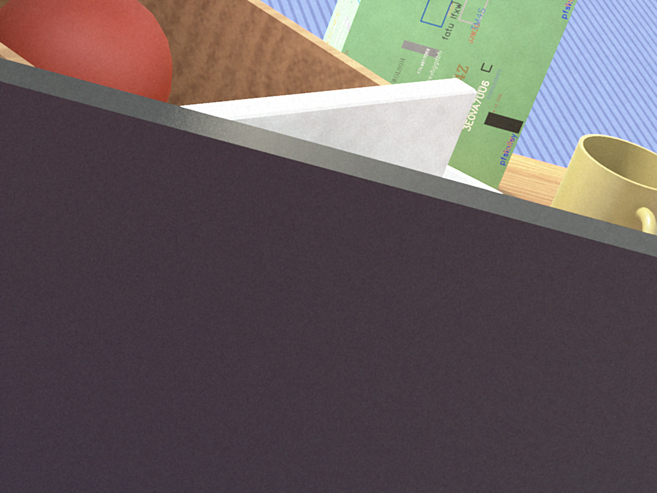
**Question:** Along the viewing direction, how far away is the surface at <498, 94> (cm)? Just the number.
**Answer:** 172.5

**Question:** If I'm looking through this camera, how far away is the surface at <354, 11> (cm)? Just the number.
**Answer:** 168

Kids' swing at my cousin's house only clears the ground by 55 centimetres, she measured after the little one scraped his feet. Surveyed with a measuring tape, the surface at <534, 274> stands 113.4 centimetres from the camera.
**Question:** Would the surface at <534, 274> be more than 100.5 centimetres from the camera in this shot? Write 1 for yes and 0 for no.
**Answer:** 1

